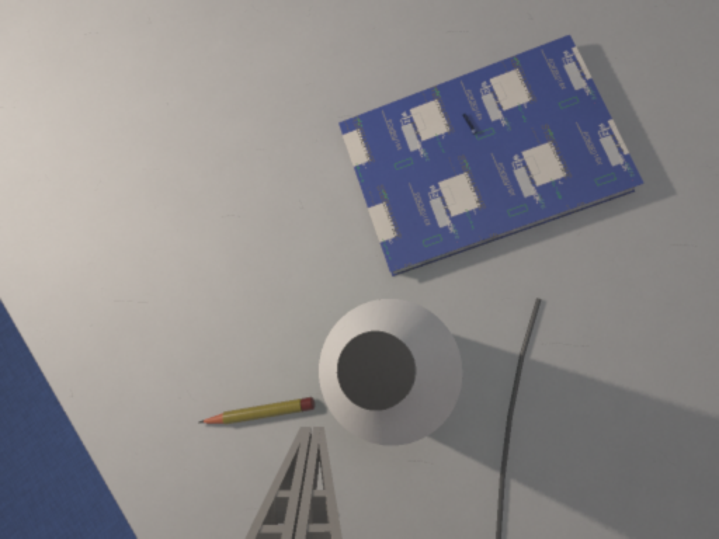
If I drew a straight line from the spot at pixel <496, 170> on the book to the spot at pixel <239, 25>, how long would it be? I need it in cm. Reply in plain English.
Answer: Going straight from the spot at pixel <496, 170> on the book to the spot at pixel <239, 25> covers 26.3cm.
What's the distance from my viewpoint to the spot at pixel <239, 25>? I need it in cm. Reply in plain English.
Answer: The spot at pixel <239, 25> is at a depth of 44cm.
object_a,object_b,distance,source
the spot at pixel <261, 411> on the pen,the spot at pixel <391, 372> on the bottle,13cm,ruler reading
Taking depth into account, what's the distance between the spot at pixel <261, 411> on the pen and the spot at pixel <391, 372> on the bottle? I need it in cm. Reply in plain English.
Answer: The direct distance between the spot at pixel <261, 411> on the pen and the spot at pixel <391, 372> on the bottle works out to 13cm.
